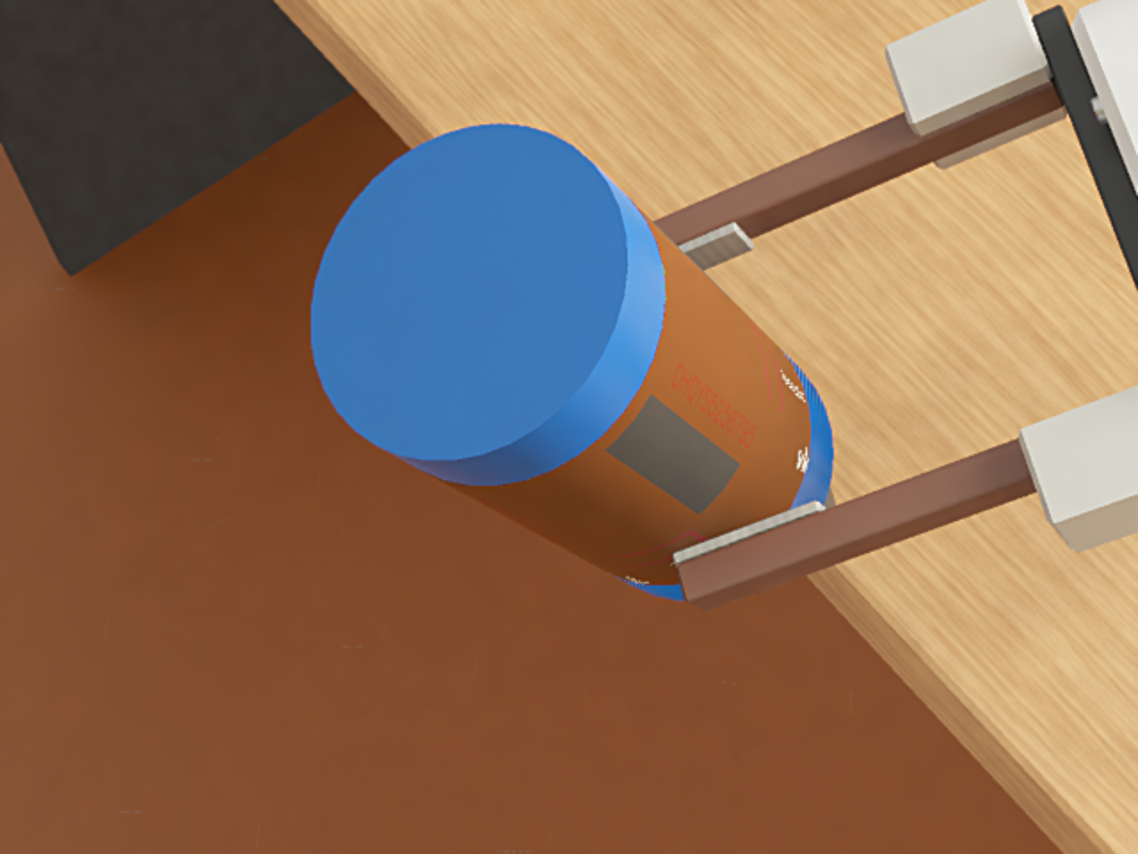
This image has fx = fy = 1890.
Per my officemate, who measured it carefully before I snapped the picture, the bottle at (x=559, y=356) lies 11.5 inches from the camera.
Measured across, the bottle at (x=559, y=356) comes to 2.2 inches.
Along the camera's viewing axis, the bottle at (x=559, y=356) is 11.5 inches out.
